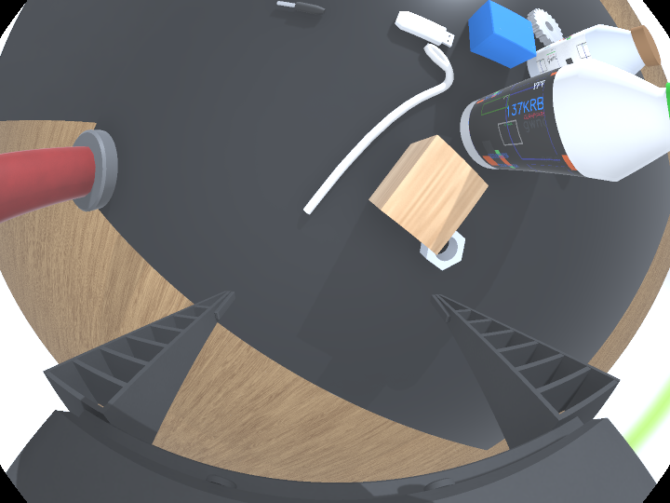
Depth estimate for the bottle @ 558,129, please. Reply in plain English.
Looks like 71mm.
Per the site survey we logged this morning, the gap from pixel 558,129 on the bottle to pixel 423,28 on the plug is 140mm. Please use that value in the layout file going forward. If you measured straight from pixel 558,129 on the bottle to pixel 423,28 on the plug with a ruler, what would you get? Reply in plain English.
No need to estimate: it's 140mm.
